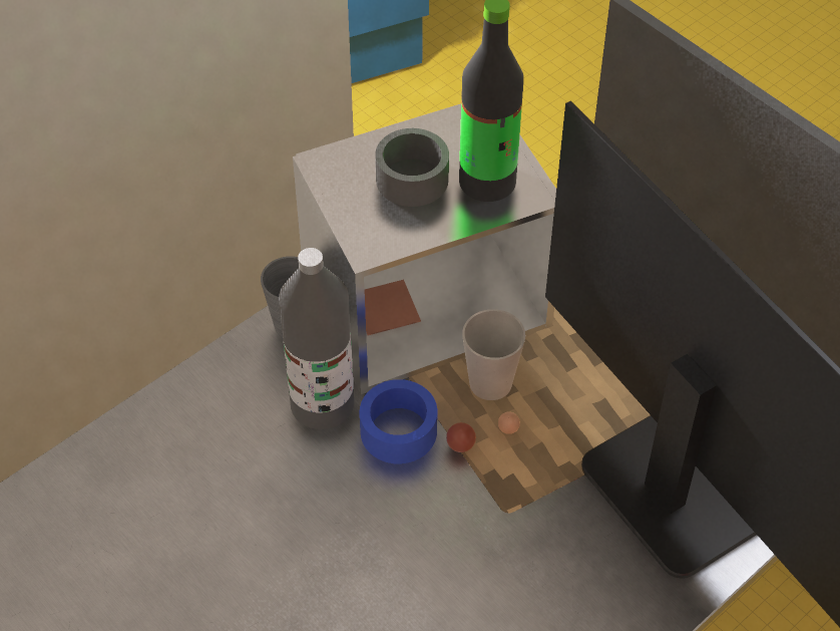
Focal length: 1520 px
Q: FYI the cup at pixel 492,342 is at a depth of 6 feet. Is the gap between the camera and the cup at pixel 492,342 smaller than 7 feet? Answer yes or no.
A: yes
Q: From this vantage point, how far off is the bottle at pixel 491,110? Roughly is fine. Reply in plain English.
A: 5 feet from the camera.
